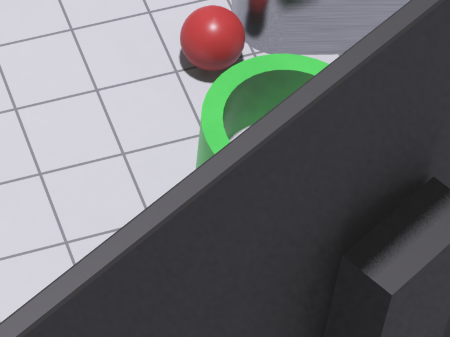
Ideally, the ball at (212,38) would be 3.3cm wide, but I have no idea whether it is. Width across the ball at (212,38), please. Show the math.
Distance ~ 107.4 cm
Edges: (183, 23), (241, 52)
Size in pixels = sqrt((241 - 183)**2 + (52 - 23)**2) = 65 px
Focal length ~ 1780 px
Physical size = distance * size in pixels / focal length = 107.4 * 65 / 1780 = 3.9 cm
